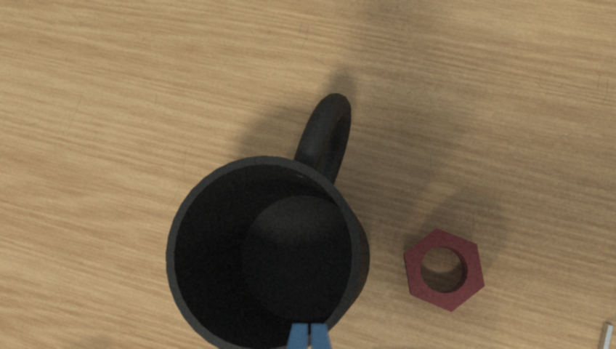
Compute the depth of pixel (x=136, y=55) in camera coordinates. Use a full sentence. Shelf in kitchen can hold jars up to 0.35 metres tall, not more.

The depth of pixel (x=136, y=55) is 0.287 metres.

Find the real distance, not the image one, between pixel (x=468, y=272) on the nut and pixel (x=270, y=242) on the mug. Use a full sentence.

The direct distance between pixel (x=468, y=272) on the nut and pixel (x=270, y=242) on the mug works out to 0.095 metres.

